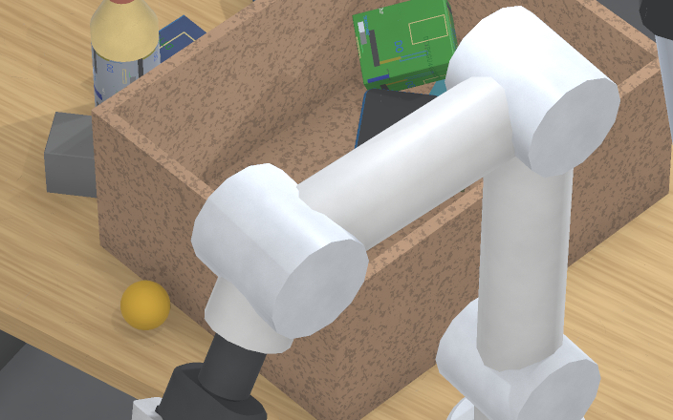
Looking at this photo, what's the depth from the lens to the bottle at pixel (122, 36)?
4.21m
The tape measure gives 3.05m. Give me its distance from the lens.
3.05m
